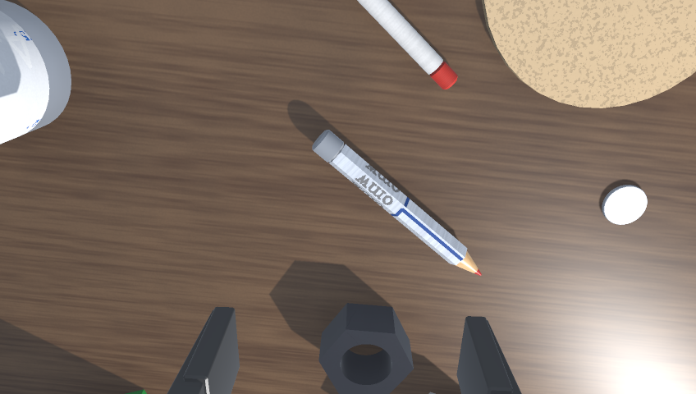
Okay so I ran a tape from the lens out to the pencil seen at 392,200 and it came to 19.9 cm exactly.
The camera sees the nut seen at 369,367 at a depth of 23.5 cm.
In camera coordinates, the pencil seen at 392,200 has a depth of 19.9 cm.
